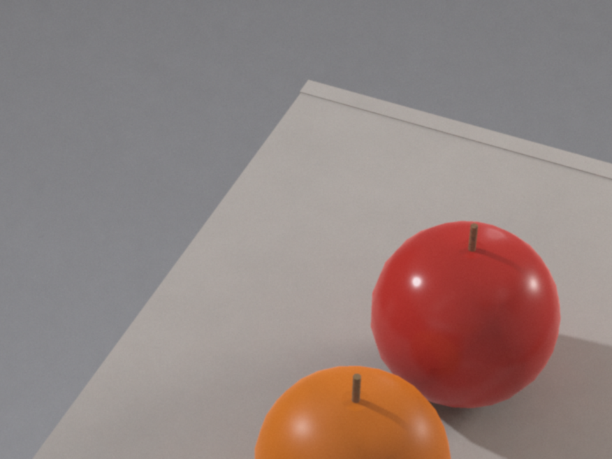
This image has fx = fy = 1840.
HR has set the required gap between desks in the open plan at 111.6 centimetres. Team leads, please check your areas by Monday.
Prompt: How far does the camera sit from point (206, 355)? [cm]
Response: 64.3

